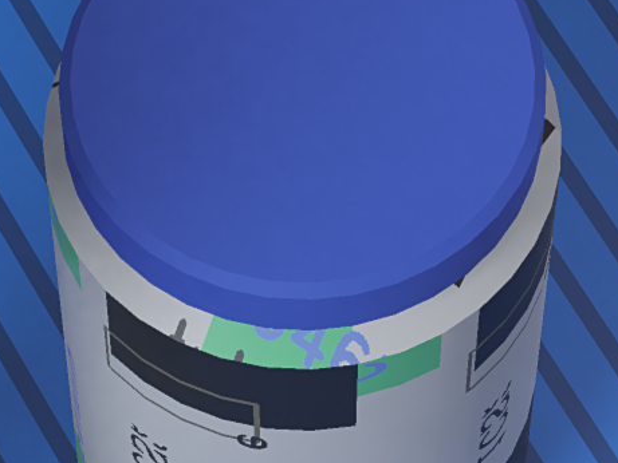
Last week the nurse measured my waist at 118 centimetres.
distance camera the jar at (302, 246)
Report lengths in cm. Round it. 66 centimetres
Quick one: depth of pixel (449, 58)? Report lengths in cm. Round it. 67 centimetres
